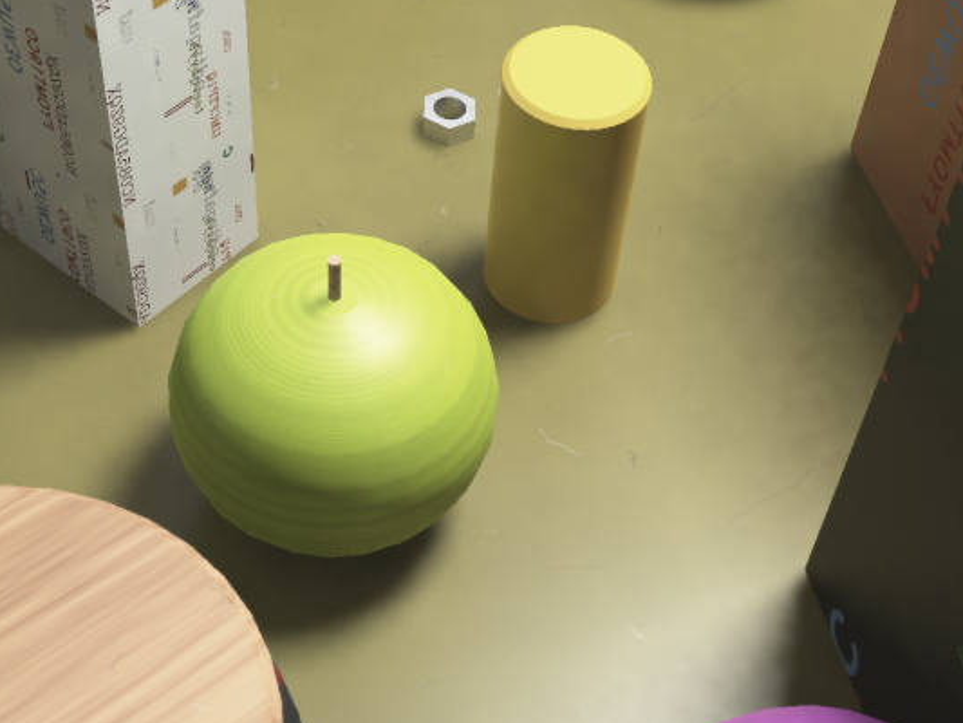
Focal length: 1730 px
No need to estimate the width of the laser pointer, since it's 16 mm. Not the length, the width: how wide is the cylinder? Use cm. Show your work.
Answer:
Distance ≈ 37.5 cm
Edge pixels: (493, 163), (632, 186)
Size in the image = √((632 − 493)² + (186 − 163)²) = 141 px
Physical size = distance × size in the image / focal length = 37.5 × 141 / 1730 = 3.1 cm
